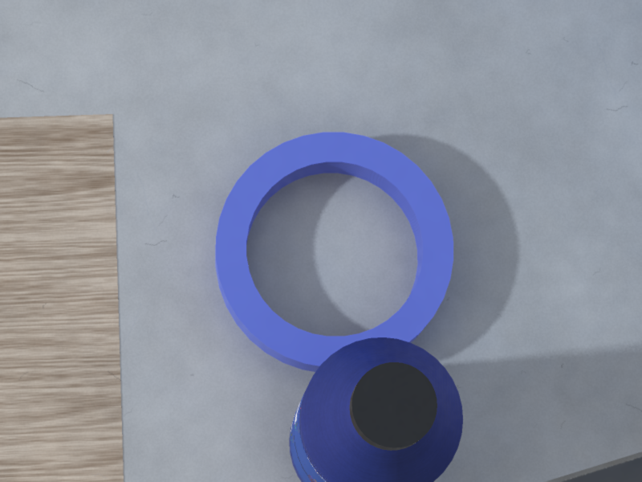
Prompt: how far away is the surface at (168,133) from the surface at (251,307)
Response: 9.2 cm

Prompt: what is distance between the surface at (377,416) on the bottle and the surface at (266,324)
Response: 16.4 cm

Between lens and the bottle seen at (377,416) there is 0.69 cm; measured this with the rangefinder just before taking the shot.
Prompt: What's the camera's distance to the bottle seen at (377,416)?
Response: That 0.69 cm doesn't fit this picture. I'd estimate 72 cm.

